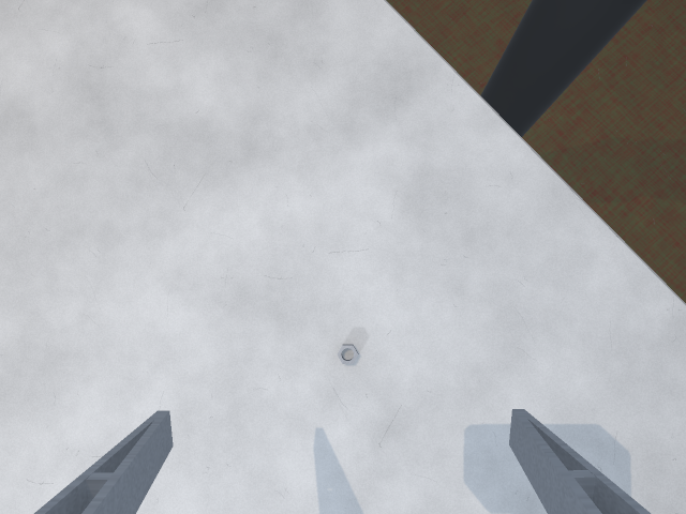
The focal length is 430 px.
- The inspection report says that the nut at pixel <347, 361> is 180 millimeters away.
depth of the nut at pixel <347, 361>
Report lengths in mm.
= 180
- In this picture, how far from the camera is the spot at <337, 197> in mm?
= 193
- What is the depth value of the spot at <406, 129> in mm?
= 195
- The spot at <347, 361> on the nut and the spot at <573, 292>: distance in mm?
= 100
